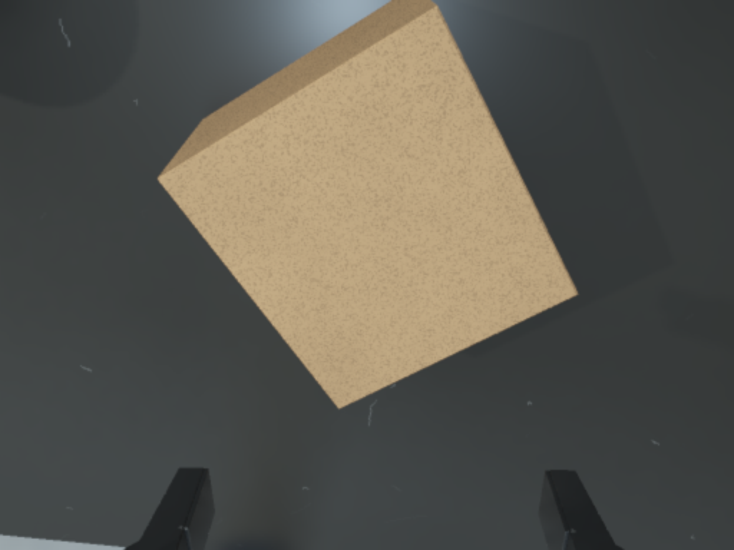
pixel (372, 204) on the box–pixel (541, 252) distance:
2.7 inches
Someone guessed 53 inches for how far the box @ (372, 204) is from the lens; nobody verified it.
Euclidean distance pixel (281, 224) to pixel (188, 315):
5.5 inches
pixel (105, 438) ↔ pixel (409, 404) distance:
7.4 inches
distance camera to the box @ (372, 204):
9 inches
